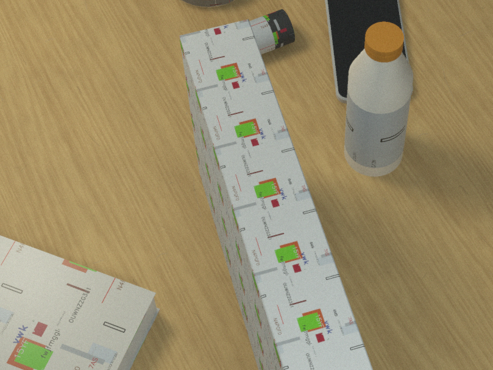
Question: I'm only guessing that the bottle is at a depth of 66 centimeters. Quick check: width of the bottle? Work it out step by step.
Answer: Depth ≈ 95.3 cm
Edges: (347, 96), (409, 101)
Apparent size = √((409 - 347)² + (101 - 96)²) = 62 px
Focal length ≈ 1170 px
True size = depth · apparent size / focal length = 95.3 · 62 / 1170 = 5.1 cm
